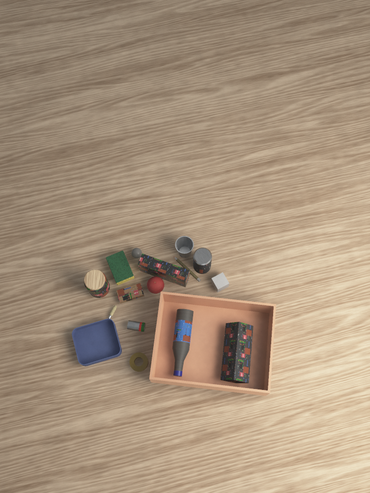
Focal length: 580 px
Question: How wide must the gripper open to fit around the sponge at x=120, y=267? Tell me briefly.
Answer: Something like 0.07 m.

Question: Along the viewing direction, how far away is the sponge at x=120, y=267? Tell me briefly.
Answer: About 2.14 m from the camera.

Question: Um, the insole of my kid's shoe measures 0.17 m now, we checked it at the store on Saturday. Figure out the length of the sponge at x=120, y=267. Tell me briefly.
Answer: around 0.11 m

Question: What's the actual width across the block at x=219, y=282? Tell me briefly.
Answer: That'd be about 0.05 m.

